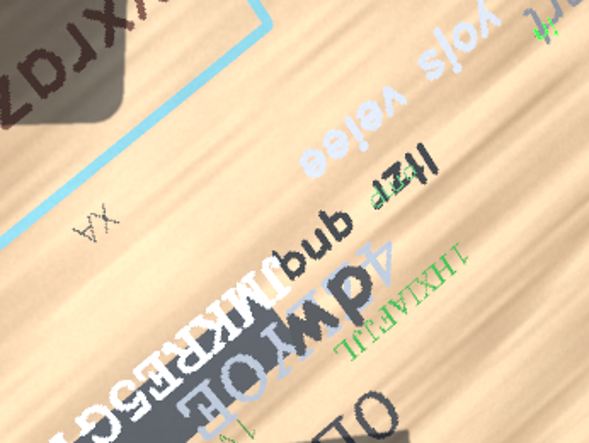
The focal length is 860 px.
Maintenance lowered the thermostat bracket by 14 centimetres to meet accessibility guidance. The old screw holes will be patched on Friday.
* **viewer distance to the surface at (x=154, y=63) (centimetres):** 13.2
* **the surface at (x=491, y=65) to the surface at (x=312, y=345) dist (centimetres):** 5.6
